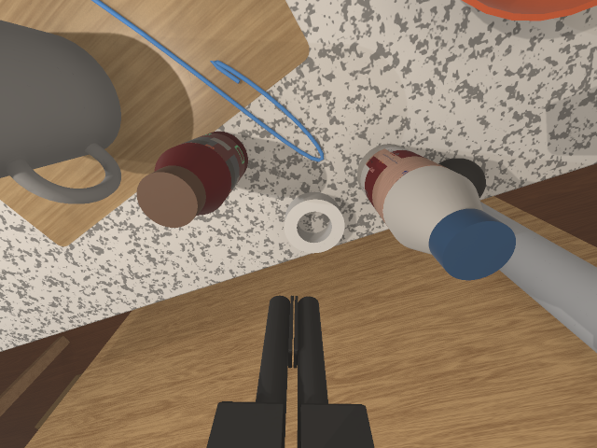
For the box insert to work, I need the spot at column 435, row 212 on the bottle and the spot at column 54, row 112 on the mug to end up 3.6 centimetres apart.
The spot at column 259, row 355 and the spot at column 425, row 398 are 34.4 centimetres apart.
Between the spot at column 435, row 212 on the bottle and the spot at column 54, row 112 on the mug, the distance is 21.8 centimetres.
